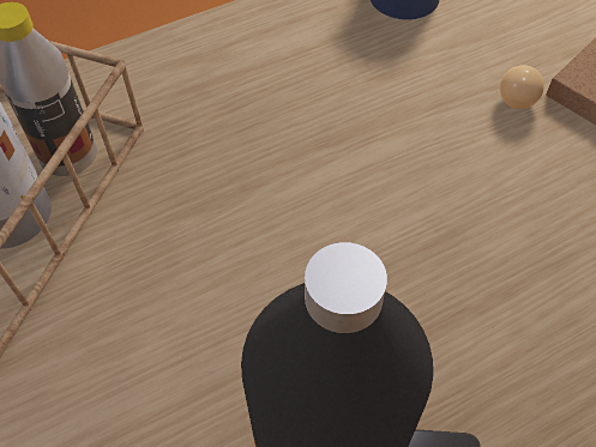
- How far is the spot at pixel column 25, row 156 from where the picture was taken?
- Approximately 23.7 in.
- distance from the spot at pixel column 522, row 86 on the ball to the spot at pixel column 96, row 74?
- Approximately 17 in.
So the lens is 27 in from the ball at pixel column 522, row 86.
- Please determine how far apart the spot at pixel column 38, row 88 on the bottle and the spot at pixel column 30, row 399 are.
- Approximately 9.7 in.
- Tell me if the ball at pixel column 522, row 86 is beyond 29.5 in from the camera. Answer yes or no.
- No.
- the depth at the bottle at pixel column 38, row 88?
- Approximately 22.9 in.
